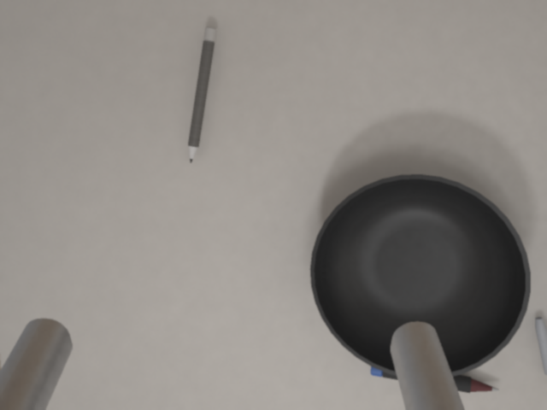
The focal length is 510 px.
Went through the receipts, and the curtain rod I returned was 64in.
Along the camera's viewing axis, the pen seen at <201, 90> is 16in out.
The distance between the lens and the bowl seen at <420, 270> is 15in.
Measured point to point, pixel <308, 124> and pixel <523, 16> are 6in apart.
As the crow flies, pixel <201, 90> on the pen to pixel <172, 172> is 3in.
